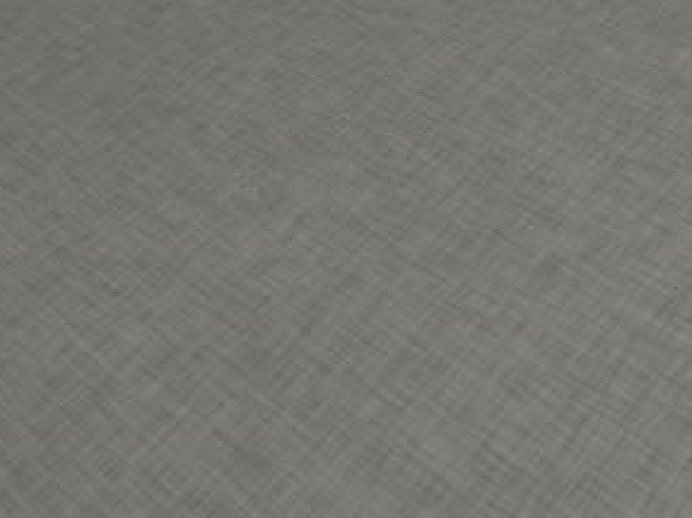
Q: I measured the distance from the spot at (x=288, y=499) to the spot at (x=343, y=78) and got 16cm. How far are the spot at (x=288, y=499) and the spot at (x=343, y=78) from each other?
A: 16cm.
